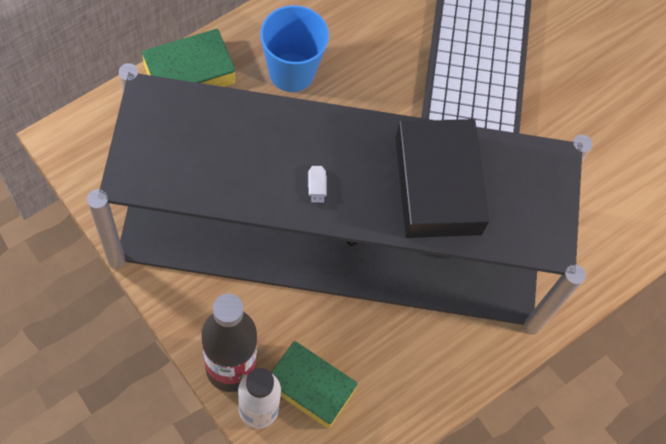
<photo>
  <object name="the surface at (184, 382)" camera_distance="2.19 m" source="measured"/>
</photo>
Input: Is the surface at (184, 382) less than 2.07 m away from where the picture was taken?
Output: no
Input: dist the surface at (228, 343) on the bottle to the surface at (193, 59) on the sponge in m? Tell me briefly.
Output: I get 0.48 m.
